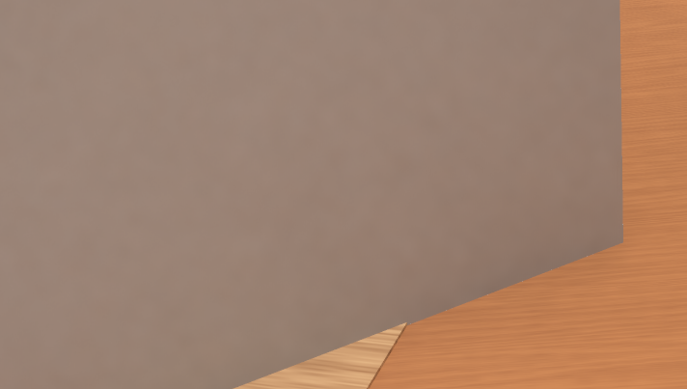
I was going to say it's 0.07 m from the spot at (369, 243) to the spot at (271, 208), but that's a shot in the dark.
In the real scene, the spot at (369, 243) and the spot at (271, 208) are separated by 0.05 m, point to point.
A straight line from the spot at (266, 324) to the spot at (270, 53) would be 0.11 m long.
